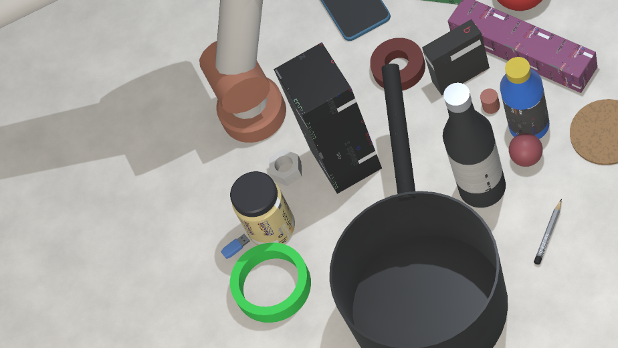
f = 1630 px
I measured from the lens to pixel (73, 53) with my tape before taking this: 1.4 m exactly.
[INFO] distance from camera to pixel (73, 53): 1.4 m
